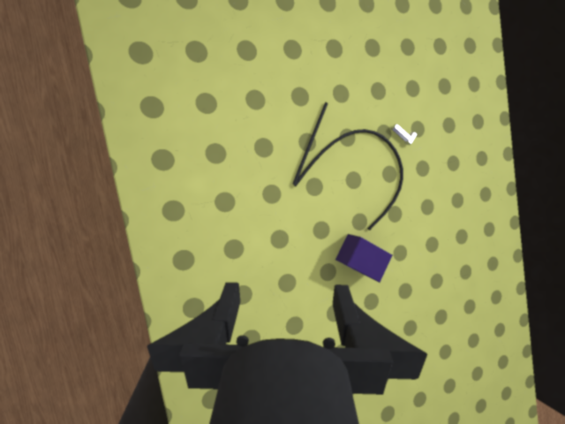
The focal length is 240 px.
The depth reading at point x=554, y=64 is 46.1 cm.
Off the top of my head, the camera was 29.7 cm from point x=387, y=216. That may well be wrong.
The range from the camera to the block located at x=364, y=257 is 27.9 cm.
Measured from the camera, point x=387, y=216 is 32.3 cm away.
